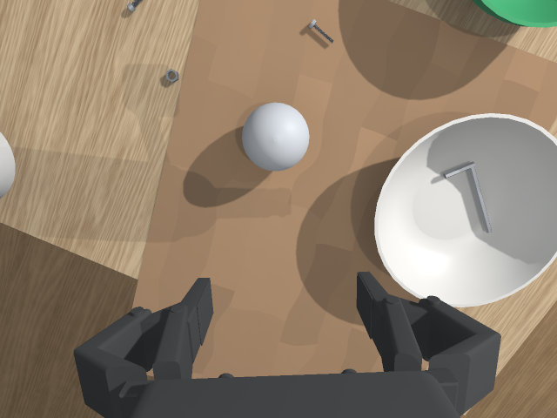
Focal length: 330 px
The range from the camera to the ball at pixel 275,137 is 10 in.
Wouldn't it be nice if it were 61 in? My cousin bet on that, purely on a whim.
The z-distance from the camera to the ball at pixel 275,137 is 10 in.
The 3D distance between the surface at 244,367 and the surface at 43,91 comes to 14 in.
